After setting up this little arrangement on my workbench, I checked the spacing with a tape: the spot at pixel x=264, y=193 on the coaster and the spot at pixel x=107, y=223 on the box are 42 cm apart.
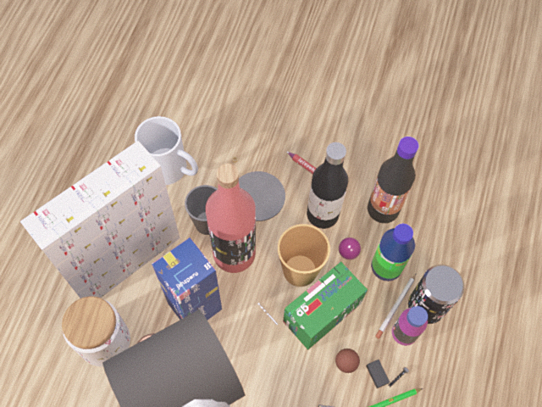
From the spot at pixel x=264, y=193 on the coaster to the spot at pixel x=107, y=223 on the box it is 42 cm.
